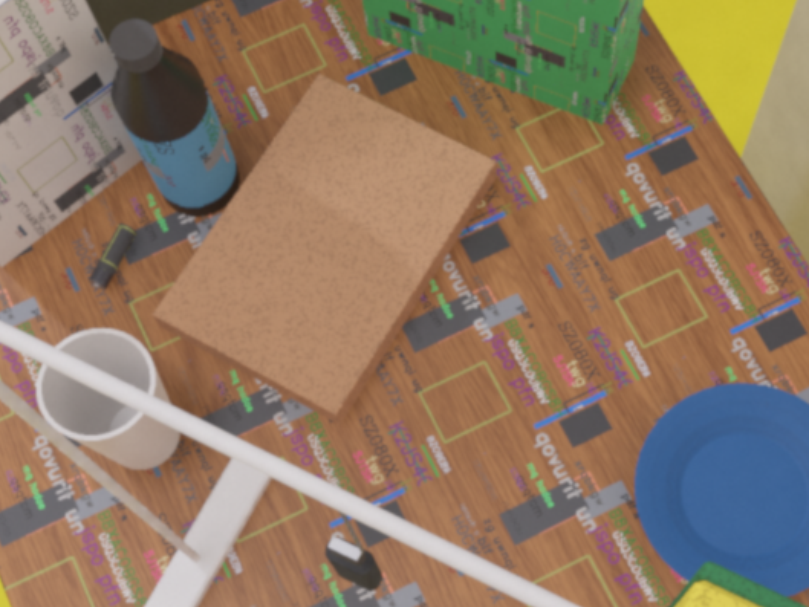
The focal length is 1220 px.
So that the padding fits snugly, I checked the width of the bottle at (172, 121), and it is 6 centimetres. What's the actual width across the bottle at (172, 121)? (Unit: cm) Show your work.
Real size = 6.0 cm (from the question)
Answer: 6.0 cm
